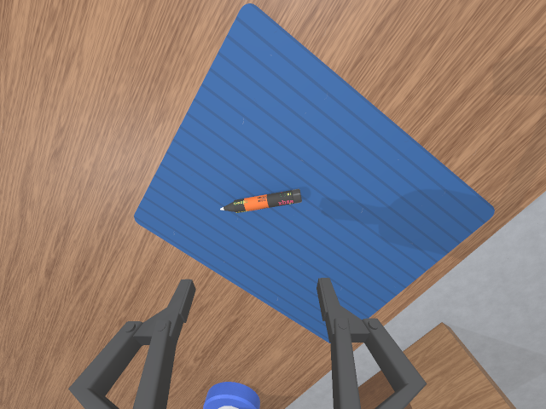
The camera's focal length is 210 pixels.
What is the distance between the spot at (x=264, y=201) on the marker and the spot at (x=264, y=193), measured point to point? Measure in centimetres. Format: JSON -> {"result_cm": 1.5}
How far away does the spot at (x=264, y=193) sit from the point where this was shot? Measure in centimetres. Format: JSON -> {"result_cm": 23.3}
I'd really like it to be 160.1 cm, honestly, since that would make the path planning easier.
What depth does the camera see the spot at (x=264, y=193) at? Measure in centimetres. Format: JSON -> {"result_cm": 23.3}
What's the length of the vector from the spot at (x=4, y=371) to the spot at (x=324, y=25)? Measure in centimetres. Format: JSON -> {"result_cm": 71.2}
